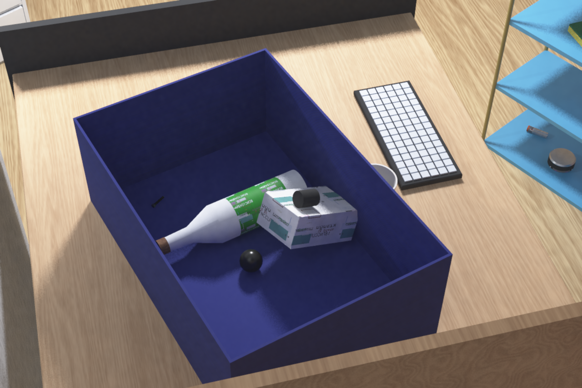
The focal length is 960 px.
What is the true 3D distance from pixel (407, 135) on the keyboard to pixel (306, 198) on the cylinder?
roughly 0.39 m
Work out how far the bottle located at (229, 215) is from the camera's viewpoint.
It's 1.77 m away.
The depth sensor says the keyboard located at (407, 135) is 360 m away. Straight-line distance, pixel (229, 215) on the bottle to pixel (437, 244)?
The distance is about 0.42 m.
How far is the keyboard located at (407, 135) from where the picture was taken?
360 m can't be right. It looks like about 2 m.
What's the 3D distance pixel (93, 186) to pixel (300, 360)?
0.57 m or so.
